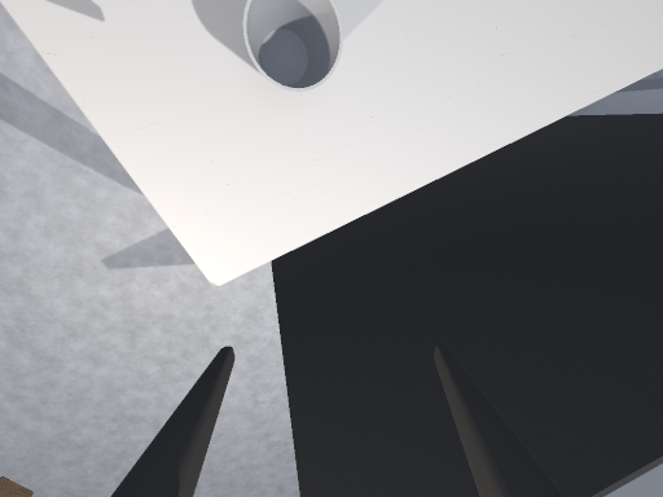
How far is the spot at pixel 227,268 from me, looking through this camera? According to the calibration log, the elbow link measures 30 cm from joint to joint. 43.8 cm
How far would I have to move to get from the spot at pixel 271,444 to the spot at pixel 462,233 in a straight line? 155.6 cm
